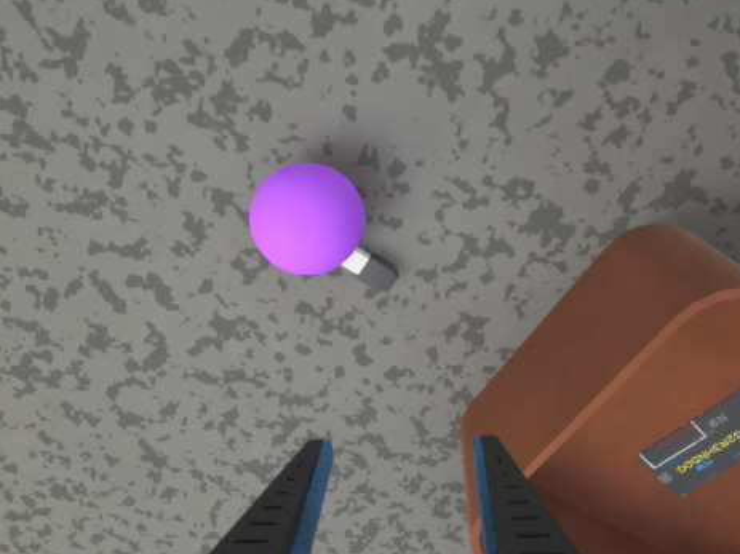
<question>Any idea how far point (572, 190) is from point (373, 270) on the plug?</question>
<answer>about 4.8 in</answer>
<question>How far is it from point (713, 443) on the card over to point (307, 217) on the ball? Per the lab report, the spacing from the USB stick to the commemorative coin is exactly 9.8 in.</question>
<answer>about 12.2 in</answer>
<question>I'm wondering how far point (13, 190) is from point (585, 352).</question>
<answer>about 12.9 in</answer>
